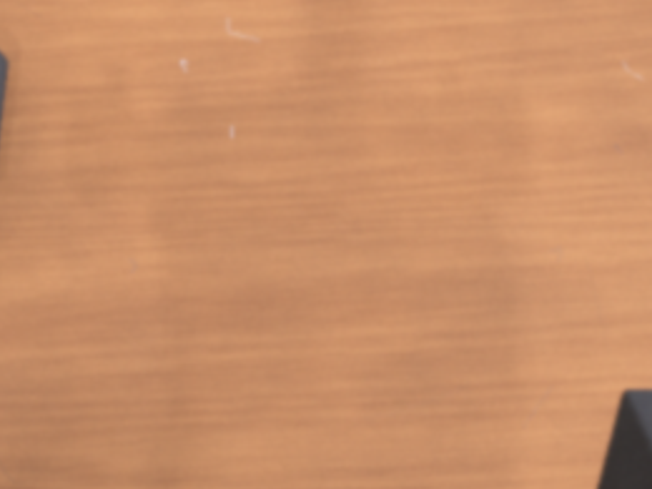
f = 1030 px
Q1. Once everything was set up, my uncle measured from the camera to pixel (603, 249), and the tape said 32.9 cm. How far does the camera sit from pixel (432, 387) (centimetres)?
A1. 32.2

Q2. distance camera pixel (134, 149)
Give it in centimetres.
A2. 32.1

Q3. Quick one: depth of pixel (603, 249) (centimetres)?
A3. 32.9

